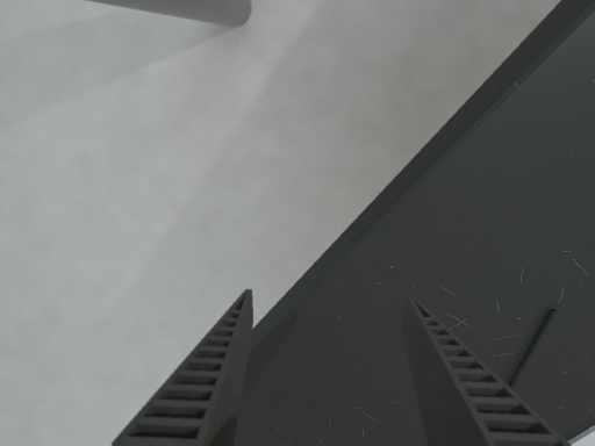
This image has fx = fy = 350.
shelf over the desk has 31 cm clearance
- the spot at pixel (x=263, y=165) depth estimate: 104 cm
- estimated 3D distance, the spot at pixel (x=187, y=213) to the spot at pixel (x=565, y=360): 106 cm
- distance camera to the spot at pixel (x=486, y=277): 18 cm
